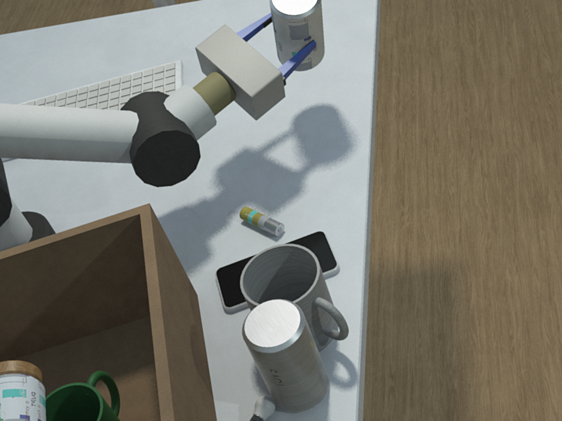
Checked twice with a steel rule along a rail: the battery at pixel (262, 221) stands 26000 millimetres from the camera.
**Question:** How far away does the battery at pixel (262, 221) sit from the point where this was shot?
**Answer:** Roughly 1144 millimetres. The 26000 millimetres figure must have the wrong number or unit.

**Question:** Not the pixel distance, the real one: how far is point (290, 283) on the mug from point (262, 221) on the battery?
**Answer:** 130 millimetres

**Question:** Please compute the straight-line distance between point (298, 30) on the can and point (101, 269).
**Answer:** 391 millimetres

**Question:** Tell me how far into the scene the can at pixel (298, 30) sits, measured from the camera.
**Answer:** 1128 millimetres

